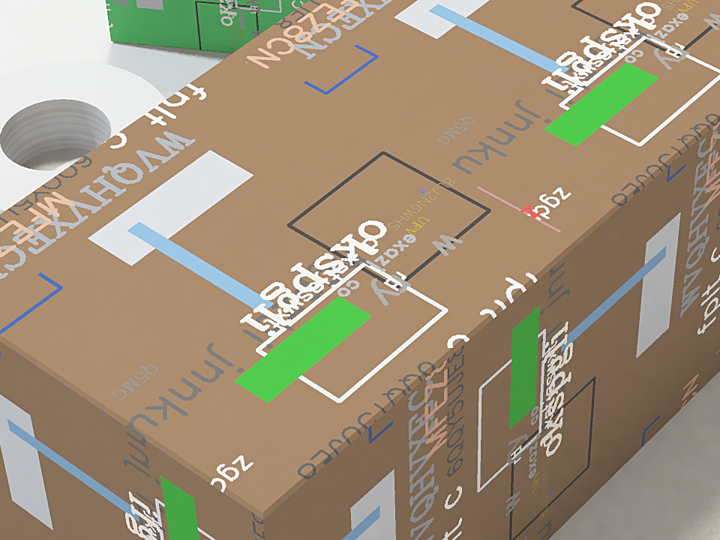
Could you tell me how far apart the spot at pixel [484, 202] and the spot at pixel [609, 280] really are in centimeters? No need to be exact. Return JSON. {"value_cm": 4}
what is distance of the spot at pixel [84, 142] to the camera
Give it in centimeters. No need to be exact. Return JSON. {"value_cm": 64}
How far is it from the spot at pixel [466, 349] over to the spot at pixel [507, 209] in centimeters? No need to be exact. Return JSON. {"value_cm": 4}
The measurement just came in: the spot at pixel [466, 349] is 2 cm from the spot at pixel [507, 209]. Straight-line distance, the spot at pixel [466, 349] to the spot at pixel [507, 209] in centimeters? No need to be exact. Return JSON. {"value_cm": 2}
